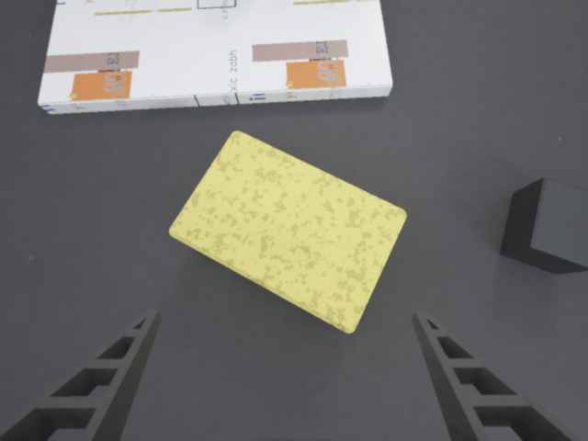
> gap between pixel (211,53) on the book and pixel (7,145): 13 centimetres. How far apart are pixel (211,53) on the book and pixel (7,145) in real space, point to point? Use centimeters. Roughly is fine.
13
